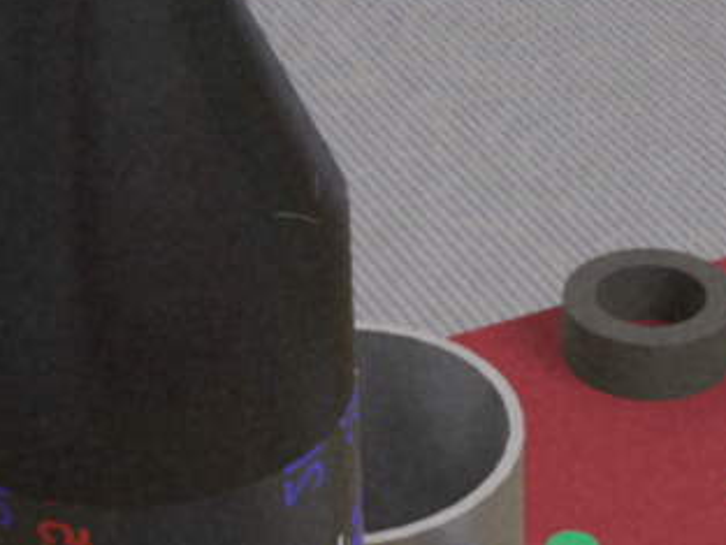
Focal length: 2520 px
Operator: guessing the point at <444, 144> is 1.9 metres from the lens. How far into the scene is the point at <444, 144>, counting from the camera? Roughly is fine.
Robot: approx. 2.54 metres
